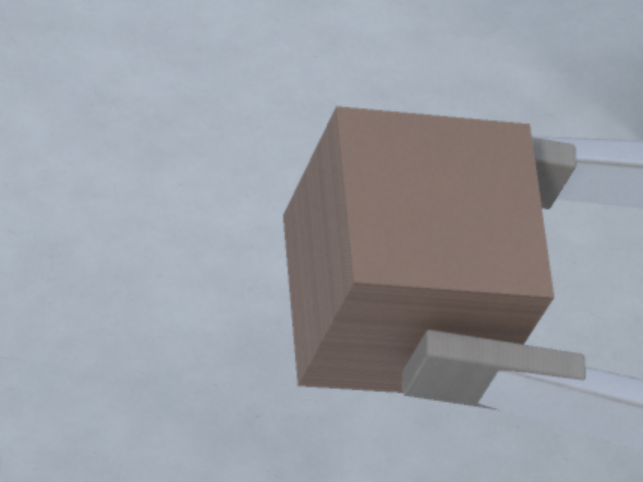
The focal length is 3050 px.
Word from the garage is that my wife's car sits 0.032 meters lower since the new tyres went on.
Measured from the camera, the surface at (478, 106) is 2.487 meters away.
